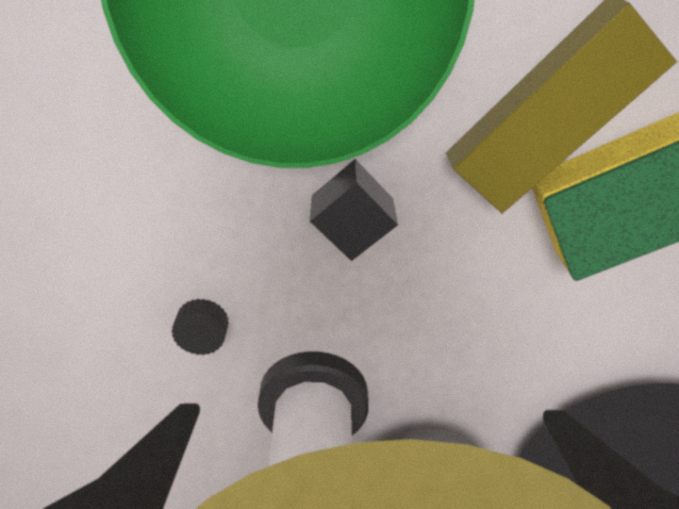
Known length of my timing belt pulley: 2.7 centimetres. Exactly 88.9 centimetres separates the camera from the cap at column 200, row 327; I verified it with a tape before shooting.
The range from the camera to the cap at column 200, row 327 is 88.9 centimetres.
